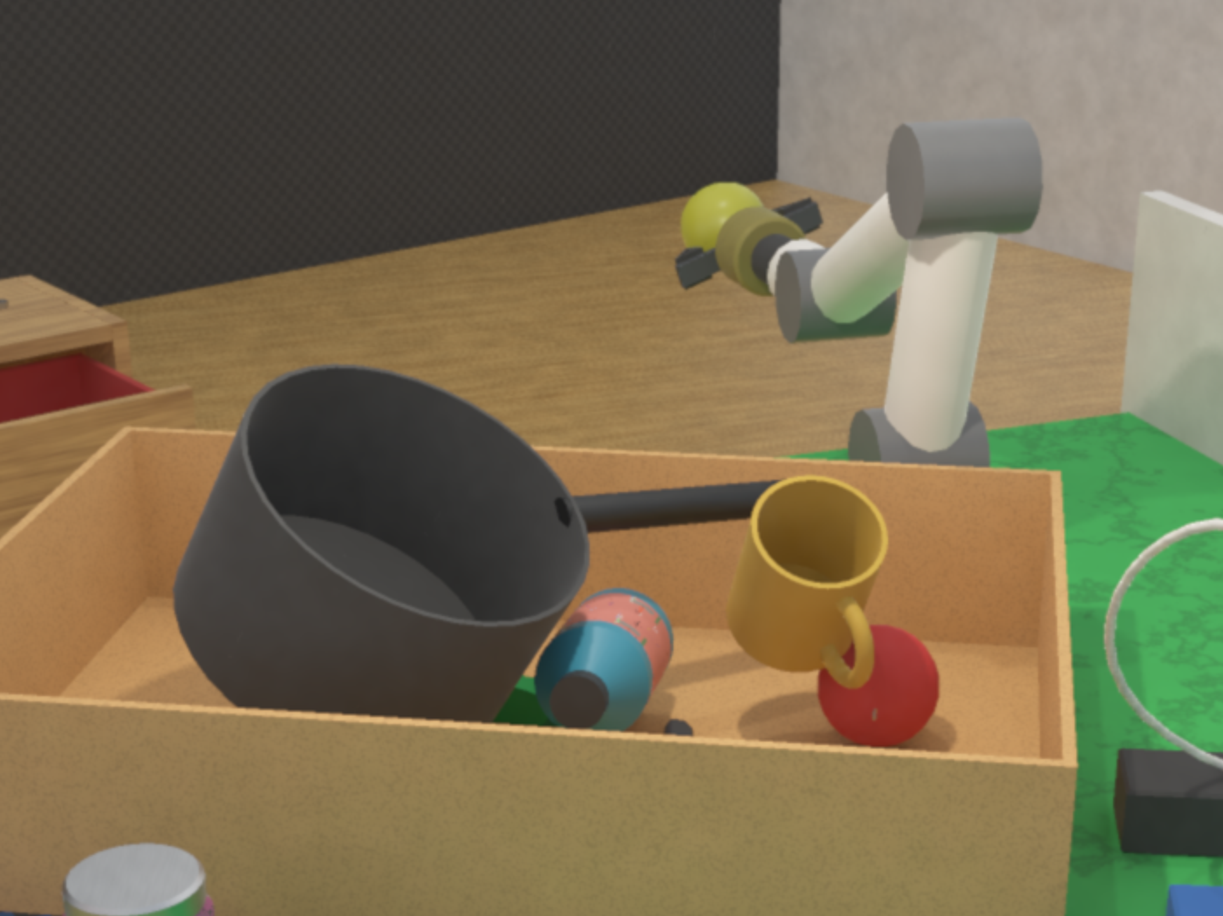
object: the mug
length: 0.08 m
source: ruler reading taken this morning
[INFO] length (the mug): 0.08 m
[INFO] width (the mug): 0.05 m
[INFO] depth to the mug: 0.95 m
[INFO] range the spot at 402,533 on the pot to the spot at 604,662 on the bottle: 0.14 m
